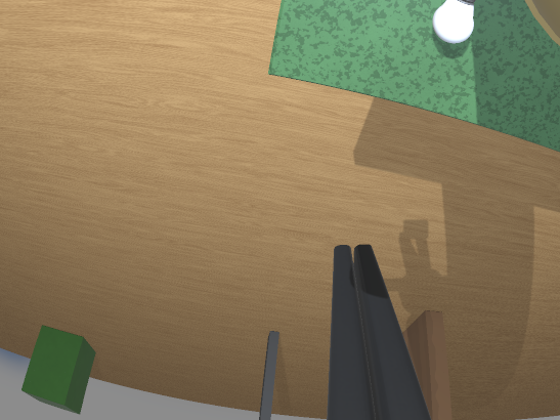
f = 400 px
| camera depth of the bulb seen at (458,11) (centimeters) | 17.9 |
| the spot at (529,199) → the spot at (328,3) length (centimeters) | 121.3 |
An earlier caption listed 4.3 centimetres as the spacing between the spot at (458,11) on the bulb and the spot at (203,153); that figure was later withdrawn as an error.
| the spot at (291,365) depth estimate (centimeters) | 254.7 |
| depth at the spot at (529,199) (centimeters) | 113 |
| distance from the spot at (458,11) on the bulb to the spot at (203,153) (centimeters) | 103 |
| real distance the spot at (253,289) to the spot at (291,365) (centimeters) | 105.8 |
